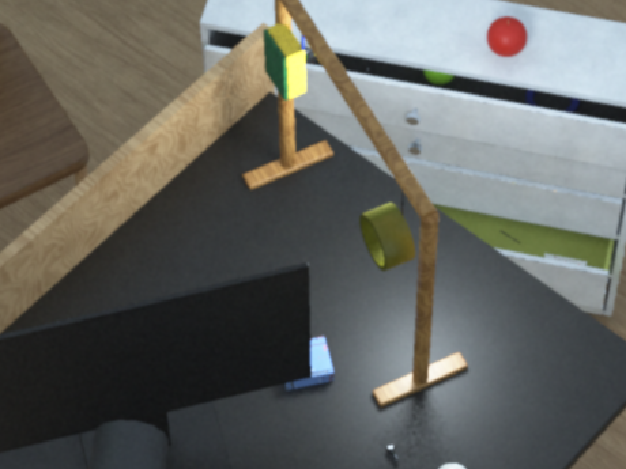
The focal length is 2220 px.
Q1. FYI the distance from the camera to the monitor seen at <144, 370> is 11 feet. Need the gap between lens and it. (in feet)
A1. 11 feet

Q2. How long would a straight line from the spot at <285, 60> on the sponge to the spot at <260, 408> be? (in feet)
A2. 1.9 feet

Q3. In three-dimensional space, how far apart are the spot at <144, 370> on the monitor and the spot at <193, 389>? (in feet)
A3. 0.4 feet

